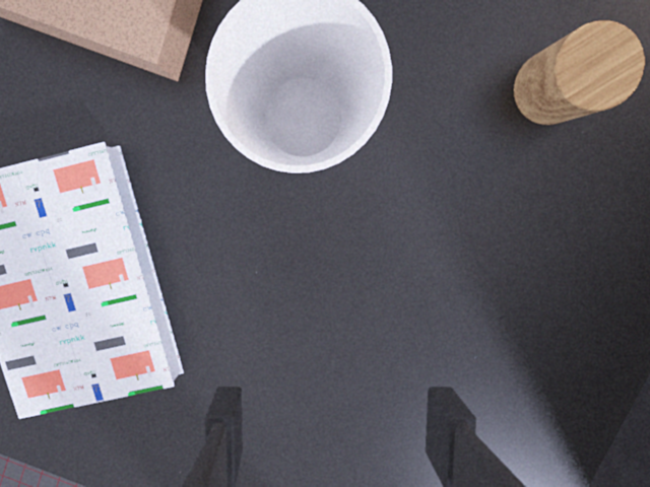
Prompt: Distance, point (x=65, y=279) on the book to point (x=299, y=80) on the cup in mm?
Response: 217 mm

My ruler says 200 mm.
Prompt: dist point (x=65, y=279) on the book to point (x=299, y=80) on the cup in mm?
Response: 200 mm

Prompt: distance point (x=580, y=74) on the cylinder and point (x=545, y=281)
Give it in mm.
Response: 131 mm

